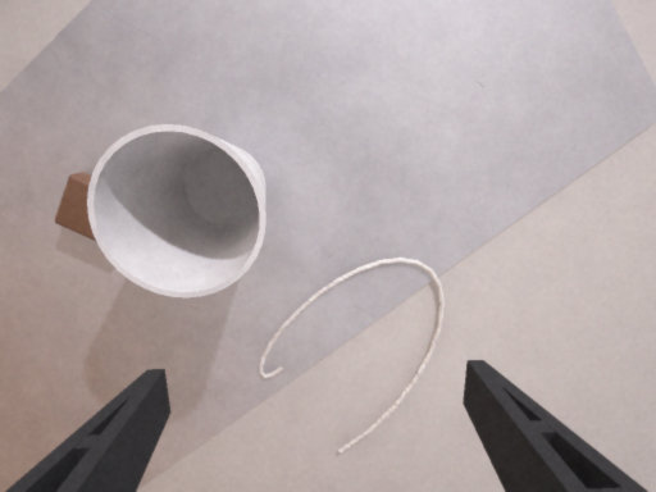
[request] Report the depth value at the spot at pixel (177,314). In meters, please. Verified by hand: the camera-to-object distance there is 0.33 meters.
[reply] 0.33m.
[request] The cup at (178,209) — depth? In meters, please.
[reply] 0.283m.
